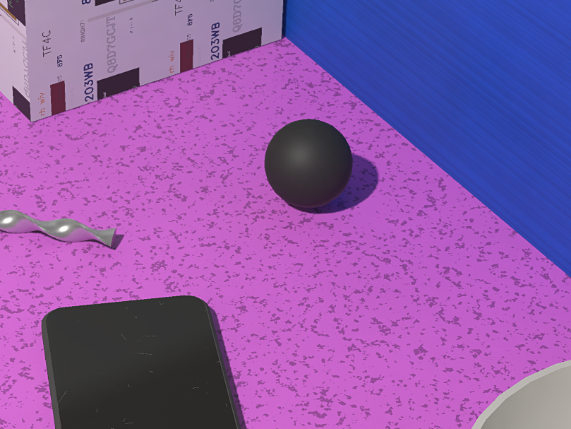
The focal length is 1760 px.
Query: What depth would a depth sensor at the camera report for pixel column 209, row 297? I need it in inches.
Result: 30.3 in.
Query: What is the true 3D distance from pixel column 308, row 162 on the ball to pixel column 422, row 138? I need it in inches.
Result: 3.4 in.
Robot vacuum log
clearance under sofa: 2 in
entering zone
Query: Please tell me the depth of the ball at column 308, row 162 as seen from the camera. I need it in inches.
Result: 31.3 in.
